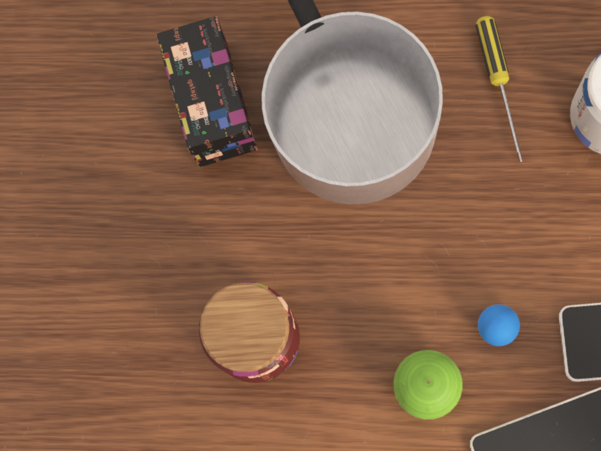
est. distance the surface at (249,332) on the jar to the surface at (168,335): 143 millimeters
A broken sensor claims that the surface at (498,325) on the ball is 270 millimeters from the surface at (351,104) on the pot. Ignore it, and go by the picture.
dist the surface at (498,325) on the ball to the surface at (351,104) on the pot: 269 millimeters
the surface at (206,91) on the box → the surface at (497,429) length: 425 millimeters
